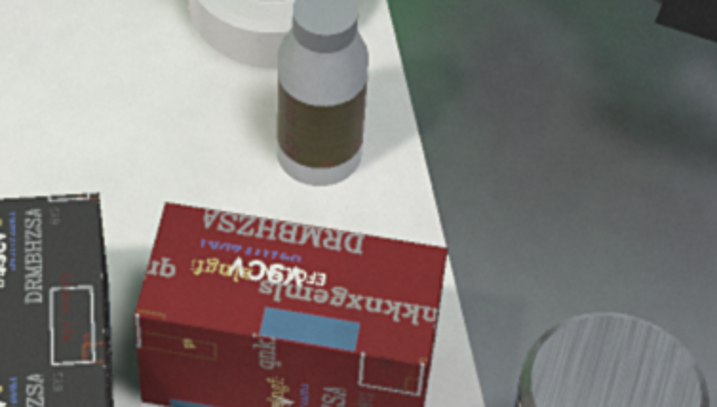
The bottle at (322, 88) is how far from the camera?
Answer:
91.6 centimetres.
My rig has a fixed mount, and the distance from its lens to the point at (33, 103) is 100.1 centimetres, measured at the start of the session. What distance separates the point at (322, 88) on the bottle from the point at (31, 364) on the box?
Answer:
19.3 centimetres.
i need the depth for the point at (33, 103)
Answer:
100.1 centimetres.
